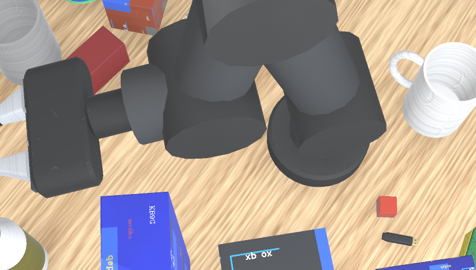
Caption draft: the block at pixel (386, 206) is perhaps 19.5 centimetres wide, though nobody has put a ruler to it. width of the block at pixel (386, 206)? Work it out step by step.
Depth ≈ 80.3 cm
Edge pixels: (376, 206), (396, 206)
Size in pixels = 396 - 376 = 20 px
Focal length ≈ 690 px
Physical size = depth · size in pixels / focal length = 80.3 · 20 / 690 = 2.3 cm
